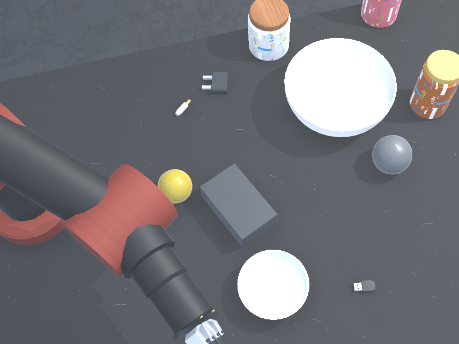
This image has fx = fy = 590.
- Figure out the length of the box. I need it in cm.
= 12.3
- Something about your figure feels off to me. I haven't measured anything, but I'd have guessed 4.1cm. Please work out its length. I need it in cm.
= 12.3
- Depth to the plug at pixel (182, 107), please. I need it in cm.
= 105.6
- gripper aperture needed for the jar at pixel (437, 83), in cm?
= 6.5
